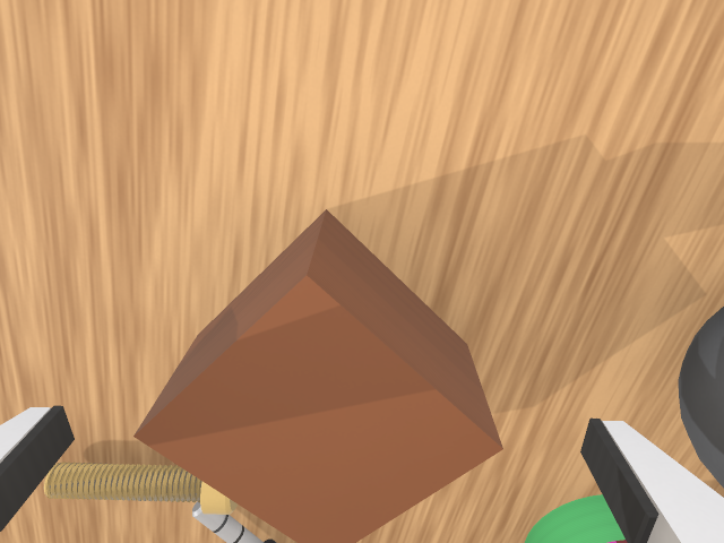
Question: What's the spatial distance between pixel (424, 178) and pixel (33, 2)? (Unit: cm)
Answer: 8.6

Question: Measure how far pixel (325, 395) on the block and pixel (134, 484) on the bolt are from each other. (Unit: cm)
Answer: 8.4

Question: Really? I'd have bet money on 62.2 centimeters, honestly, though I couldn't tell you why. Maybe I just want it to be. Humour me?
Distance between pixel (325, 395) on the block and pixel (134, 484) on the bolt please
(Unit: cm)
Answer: 8.4

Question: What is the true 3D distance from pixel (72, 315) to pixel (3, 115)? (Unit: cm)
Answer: 5

